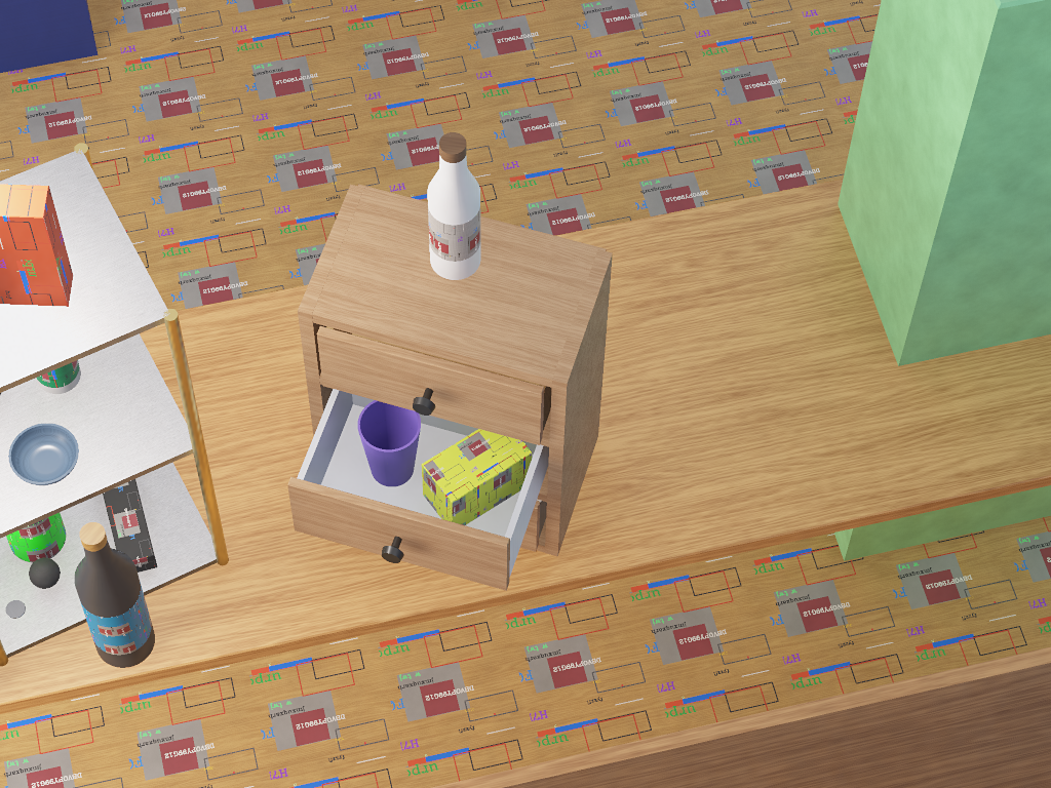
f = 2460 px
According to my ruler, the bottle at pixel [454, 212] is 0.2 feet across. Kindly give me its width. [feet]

0.2 feet

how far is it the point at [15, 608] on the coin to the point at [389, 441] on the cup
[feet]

1.8 feet

